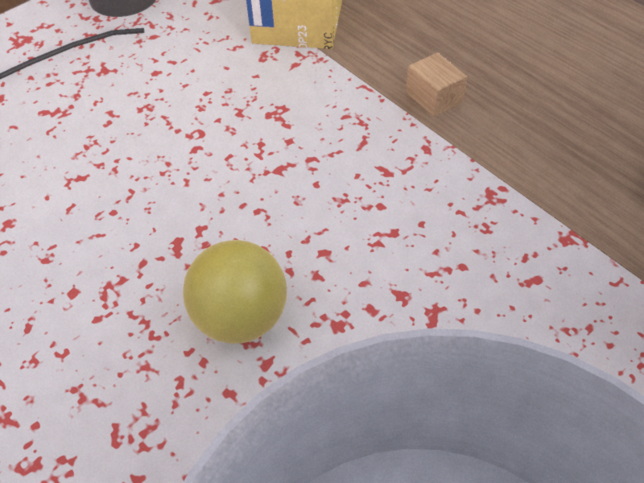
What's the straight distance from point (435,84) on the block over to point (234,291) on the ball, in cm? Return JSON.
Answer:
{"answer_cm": 22.7}
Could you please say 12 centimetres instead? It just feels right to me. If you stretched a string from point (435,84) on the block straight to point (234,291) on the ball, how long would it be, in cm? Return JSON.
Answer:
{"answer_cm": 22.7}
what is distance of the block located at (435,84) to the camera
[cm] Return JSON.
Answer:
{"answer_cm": 47.4}
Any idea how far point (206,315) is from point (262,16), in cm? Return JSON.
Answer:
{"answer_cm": 27.8}
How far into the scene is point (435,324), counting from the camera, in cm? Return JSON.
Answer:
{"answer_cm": 38.8}
